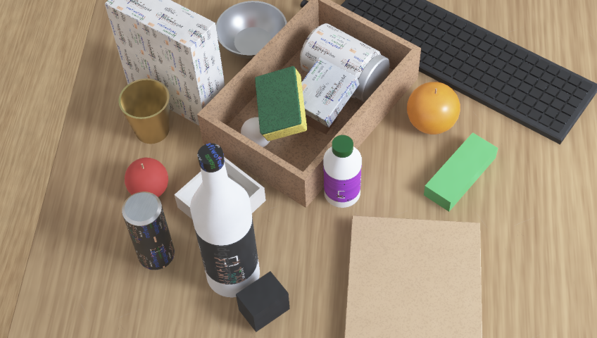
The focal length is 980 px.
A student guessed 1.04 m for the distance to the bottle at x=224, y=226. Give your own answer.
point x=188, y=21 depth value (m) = 1.4
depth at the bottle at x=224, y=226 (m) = 1.21
